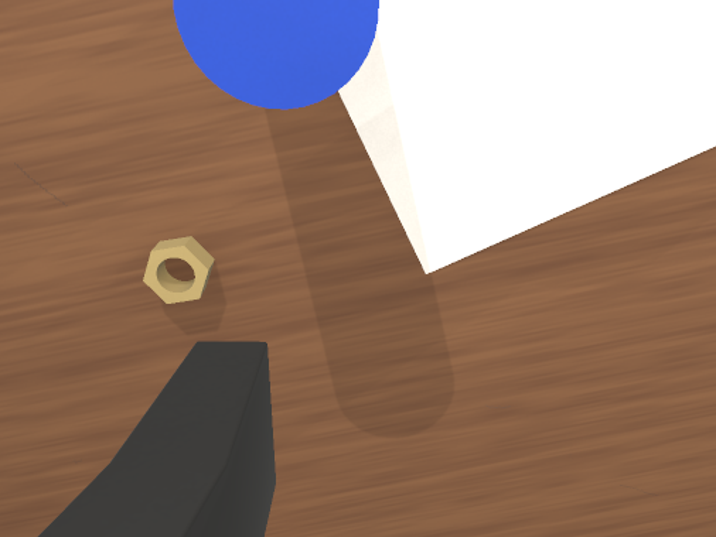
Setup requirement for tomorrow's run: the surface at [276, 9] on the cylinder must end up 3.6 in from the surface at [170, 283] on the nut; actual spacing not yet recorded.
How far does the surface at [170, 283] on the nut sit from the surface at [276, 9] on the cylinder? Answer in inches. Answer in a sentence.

The Euclidean distance from the surface at [276, 9] on the cylinder to the surface at [170, 283] on the nut measures 4.9 in.

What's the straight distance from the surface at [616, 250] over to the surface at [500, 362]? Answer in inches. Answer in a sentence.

Taking depth into account, the surface at [616, 250] and the surface at [500, 362] are 2.3 in apart.

